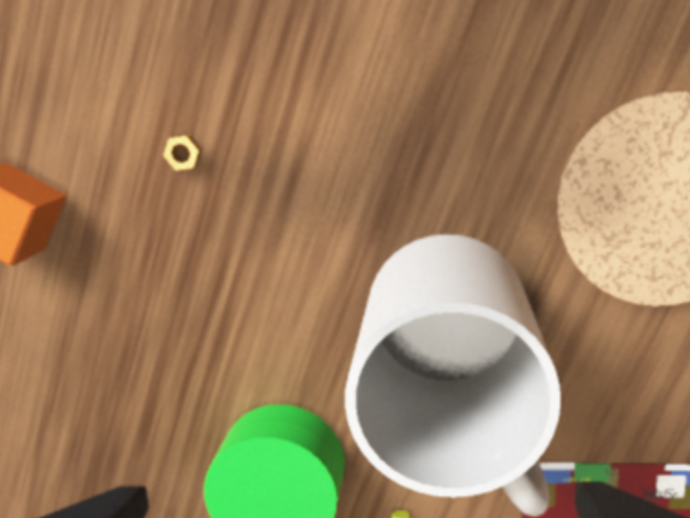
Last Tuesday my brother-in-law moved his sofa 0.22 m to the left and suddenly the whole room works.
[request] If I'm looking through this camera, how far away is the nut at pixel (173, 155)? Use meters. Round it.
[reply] Approx. 0.32 m.
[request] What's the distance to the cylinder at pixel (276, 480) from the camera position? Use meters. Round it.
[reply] Approx. 0.32 m.
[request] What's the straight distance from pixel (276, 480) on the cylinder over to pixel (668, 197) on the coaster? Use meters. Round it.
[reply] Approx. 0.21 m.
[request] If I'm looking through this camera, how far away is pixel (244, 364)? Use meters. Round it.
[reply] Approx. 0.34 m.
